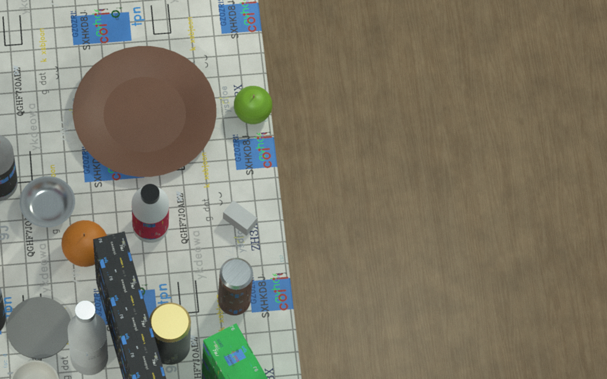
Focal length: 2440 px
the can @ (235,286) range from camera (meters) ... 3.83
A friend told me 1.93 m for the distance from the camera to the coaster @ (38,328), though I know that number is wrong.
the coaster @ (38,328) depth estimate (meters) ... 3.92
